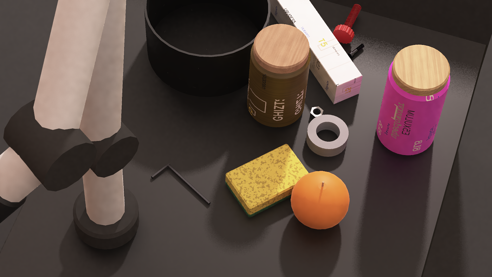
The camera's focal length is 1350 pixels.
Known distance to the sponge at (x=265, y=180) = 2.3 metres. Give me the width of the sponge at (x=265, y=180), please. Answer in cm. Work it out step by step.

Distance from the camera = 230.0 cm (as stated)
Opposite edges: (256, 158), (279, 202)
Size in pixels = sqrt((279 - 256)**2 + (202 - 158)**2) = 50 px
True size = distance from the camera * size in pixels / focal length = 230.0 * 50 / 1350 = 8.5 cm
